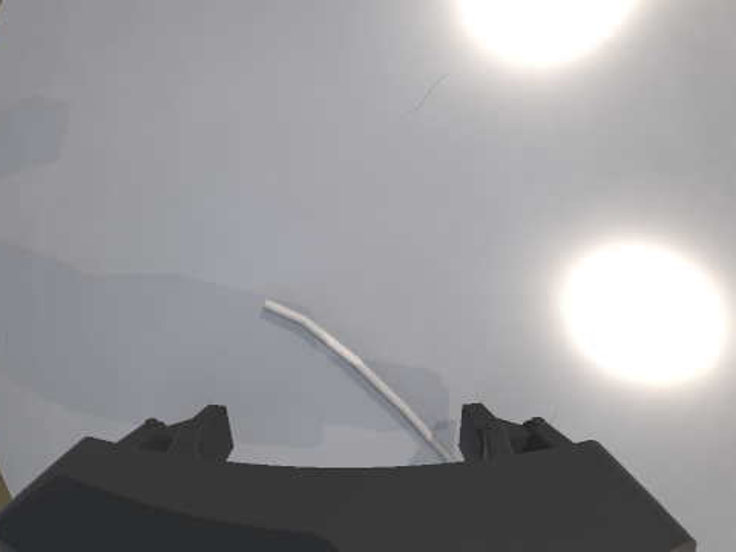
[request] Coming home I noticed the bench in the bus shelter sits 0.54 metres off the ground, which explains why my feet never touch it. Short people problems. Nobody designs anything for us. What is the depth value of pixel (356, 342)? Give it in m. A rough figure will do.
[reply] 0.13
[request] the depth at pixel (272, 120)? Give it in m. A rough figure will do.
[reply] 0.12
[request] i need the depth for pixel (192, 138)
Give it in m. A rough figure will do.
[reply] 0.13
